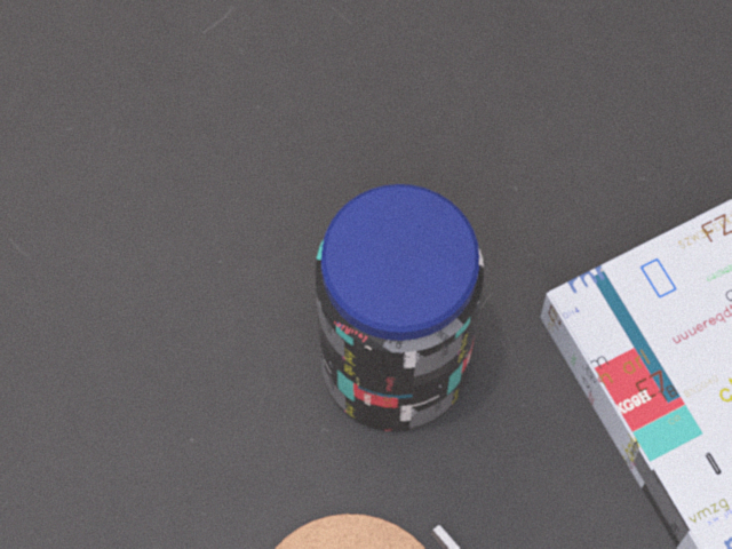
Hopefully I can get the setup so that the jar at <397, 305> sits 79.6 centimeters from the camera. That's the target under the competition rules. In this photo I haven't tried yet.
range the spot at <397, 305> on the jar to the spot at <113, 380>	20 centimeters
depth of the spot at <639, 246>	91.4 centimeters
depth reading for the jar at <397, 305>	78.4 centimeters
